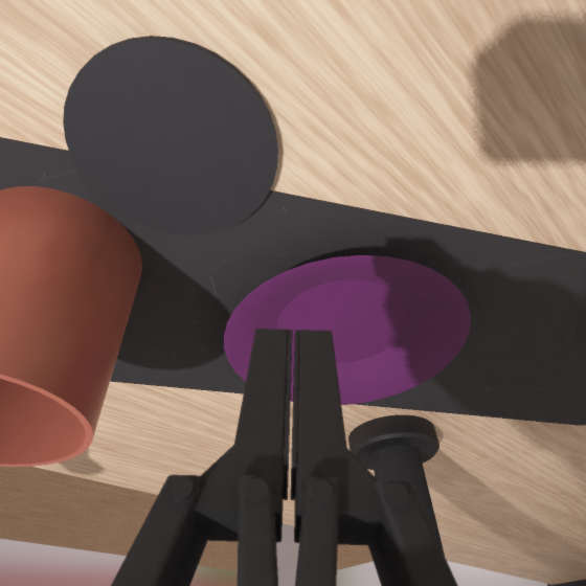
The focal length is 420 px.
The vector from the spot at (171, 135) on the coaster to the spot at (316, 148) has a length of 0.068 m.
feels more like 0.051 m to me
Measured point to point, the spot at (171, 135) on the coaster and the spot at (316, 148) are 0.068 m apart.
